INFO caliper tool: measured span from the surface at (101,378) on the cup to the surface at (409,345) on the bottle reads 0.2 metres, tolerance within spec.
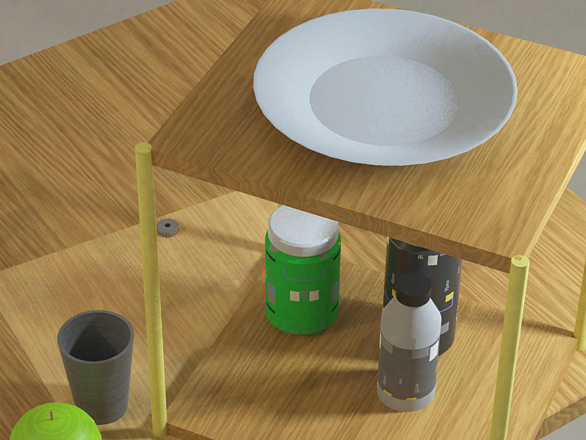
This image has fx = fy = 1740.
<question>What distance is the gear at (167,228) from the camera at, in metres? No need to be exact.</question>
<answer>It's 1.3 metres away.</answer>
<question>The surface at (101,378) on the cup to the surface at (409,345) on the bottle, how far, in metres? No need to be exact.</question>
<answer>I get 0.2 metres.</answer>
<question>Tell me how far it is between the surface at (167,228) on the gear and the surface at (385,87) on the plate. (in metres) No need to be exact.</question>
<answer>Straight line: 0.3 metres.</answer>
